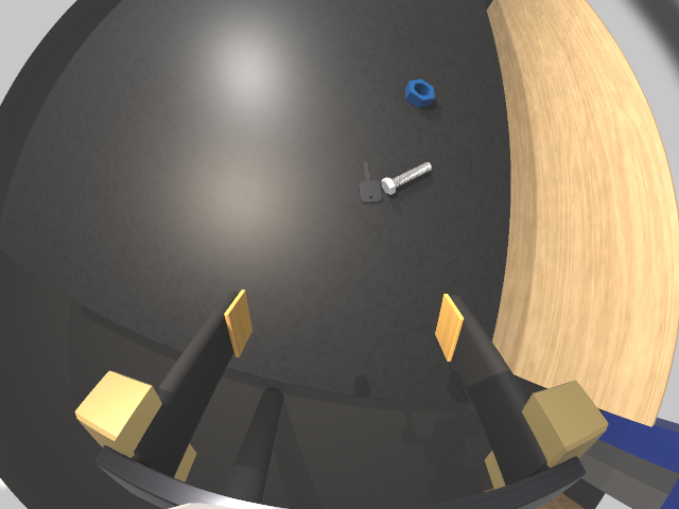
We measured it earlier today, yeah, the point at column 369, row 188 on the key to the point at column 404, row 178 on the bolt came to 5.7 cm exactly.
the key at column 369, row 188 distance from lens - 39.7 cm
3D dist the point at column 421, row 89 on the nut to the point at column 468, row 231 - 28.5 cm
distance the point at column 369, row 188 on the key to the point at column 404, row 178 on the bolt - 5.7 cm
